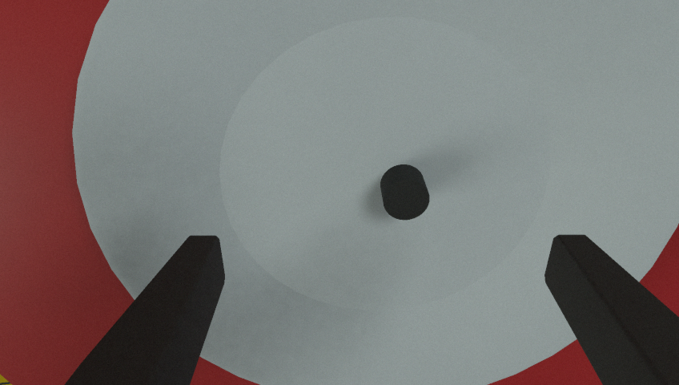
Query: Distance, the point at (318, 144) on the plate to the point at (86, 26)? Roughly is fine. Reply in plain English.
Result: The distance is about 9 cm.
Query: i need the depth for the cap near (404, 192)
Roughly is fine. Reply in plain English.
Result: Around 19 cm.
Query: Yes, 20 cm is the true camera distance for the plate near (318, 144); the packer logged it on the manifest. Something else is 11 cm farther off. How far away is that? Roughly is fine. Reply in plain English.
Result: Going by the figure you gave, it's 31 cm.
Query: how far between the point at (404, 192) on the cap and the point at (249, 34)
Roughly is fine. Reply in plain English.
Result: 8 cm
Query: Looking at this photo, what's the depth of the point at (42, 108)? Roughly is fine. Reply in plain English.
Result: The camera is 20 cm from the point at (42, 108).
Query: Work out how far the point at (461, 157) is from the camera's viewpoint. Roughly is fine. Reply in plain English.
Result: The camera is 20 cm from the point at (461, 157).
